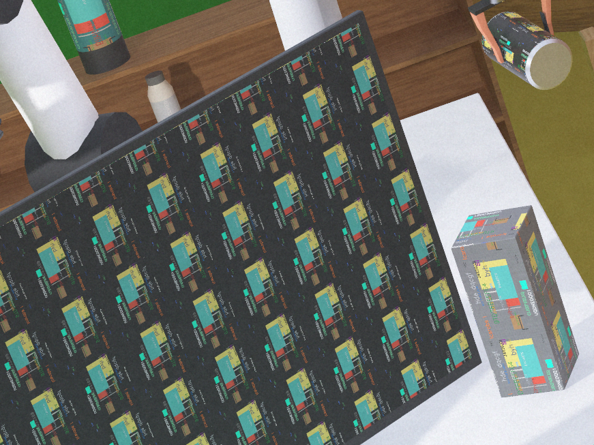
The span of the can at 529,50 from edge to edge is 0.06 metres.
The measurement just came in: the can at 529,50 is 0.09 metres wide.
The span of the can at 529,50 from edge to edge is 0.09 metres.
